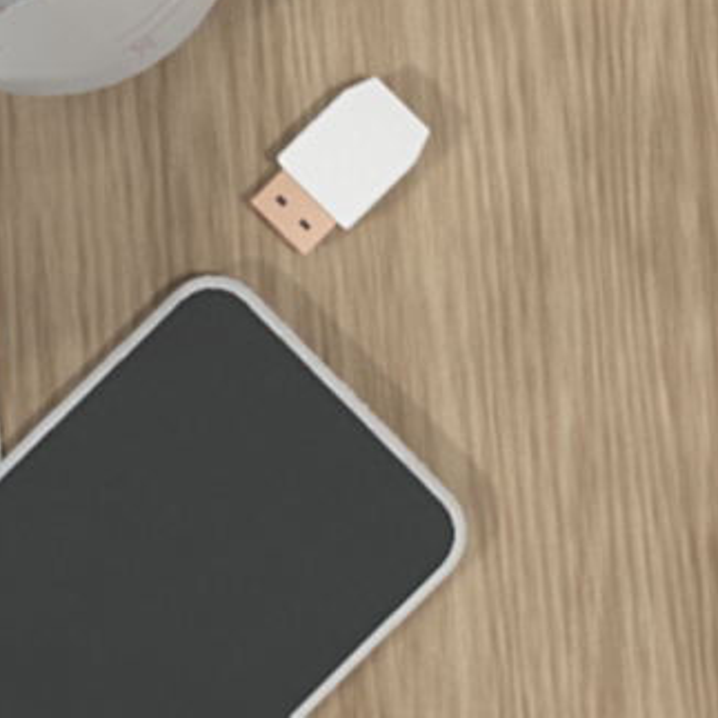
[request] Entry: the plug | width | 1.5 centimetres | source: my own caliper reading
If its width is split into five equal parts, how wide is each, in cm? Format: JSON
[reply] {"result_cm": 0.3}
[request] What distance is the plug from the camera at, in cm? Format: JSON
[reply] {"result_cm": 26}
